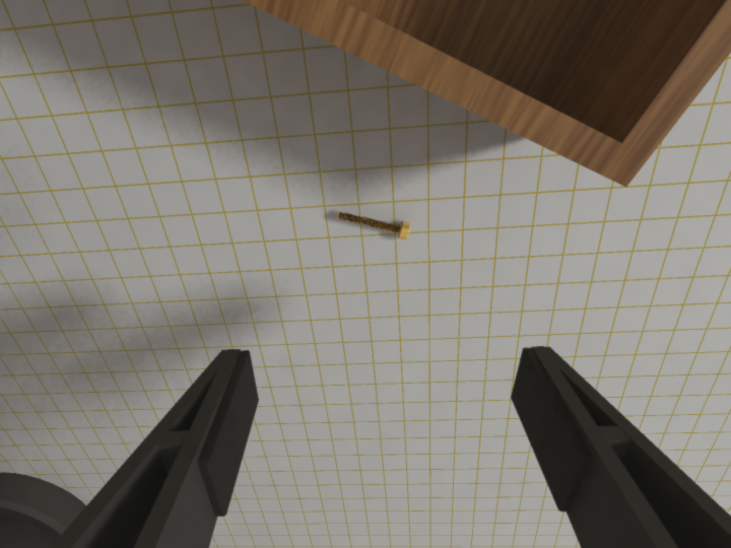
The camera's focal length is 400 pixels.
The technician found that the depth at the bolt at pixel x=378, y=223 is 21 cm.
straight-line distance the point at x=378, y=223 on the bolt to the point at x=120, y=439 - 27 cm.
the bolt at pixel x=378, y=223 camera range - 21 cm.
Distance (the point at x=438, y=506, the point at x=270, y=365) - 20 cm.
